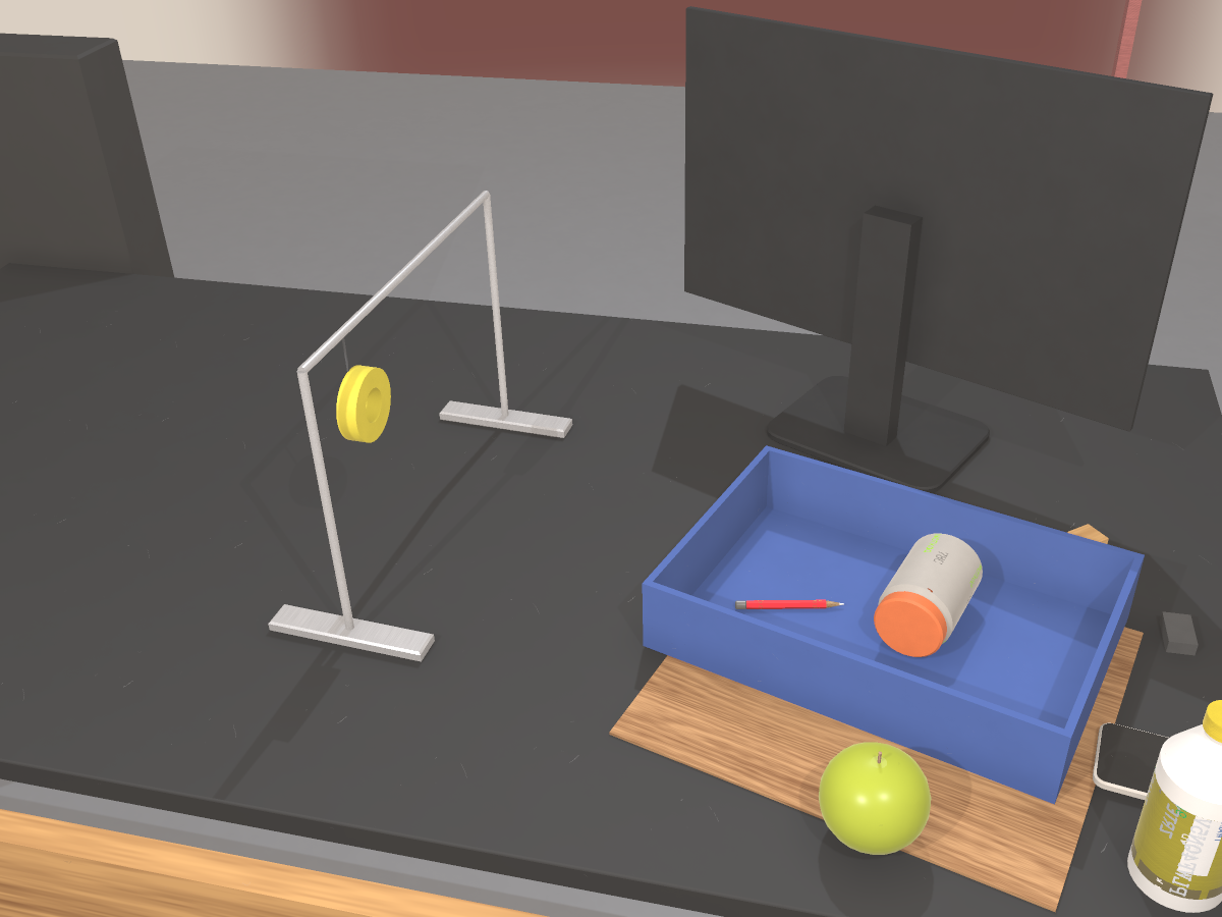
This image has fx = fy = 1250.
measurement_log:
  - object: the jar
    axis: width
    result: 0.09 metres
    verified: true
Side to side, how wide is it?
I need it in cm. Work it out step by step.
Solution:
Actual size ≈ 9.0 cm (from the question)
Answer: 9.0 cm
